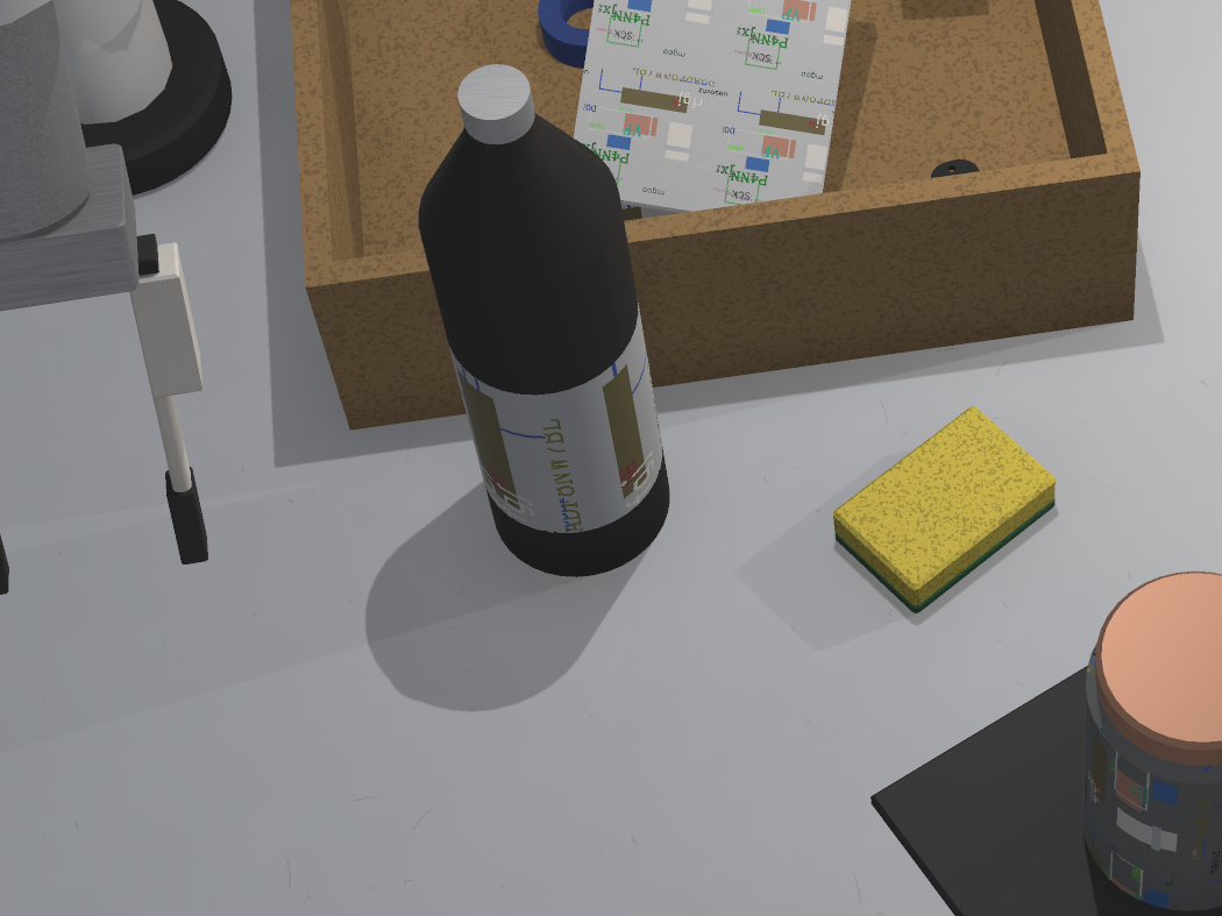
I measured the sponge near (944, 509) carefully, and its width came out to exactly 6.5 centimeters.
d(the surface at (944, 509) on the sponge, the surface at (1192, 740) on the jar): 47.9 centimeters
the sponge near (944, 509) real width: 6.5 centimeters
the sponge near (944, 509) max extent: 9.8 centimeters
